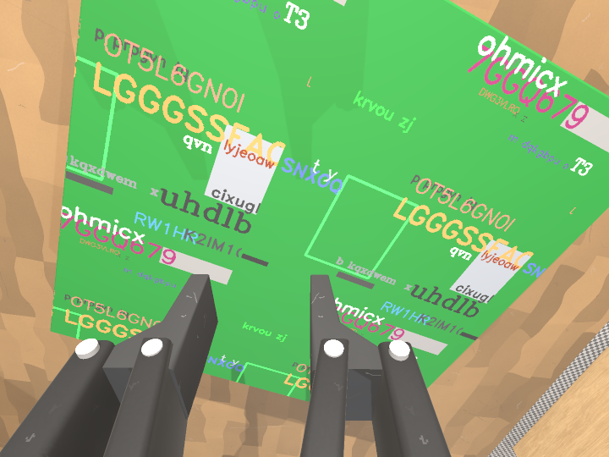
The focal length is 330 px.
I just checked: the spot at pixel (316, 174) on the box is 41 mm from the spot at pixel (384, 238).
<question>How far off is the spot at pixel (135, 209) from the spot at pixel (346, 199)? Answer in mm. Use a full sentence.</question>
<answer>A straight line from the spot at pixel (346, 199) to the spot at pixel (135, 209) would be 85 mm long.</answer>
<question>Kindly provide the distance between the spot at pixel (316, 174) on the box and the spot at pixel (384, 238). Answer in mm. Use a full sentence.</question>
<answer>In the real scene, the spot at pixel (316, 174) on the box and the spot at pixel (384, 238) are separated by 41 mm, point to point.</answer>
